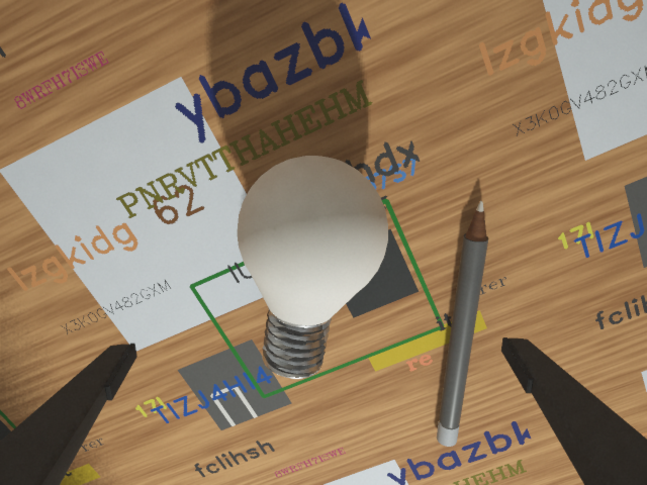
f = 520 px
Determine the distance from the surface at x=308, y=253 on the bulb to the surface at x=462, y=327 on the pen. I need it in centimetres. ~10 centimetres
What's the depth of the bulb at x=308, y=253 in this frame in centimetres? ~16.7 centimetres
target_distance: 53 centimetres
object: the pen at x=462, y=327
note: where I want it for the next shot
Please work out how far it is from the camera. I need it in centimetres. ~23.3 centimetres
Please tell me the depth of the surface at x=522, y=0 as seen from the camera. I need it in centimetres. ~18.8 centimetres
